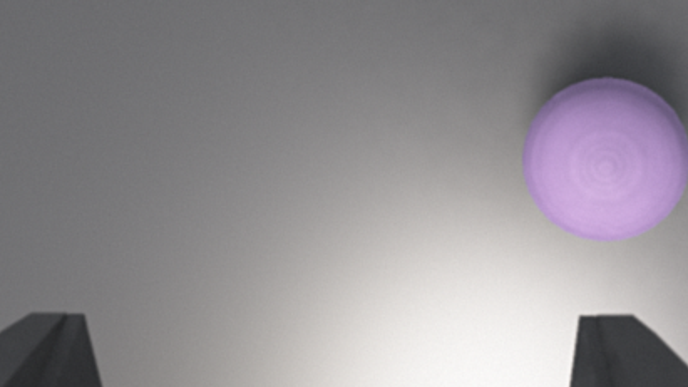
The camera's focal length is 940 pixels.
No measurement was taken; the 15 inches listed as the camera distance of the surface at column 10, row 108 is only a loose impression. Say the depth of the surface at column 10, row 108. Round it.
16 inches.

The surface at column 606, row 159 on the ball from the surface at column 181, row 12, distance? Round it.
7 inches.

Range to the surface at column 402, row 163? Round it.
15 inches.

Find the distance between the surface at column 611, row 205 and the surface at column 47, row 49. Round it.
10 inches.

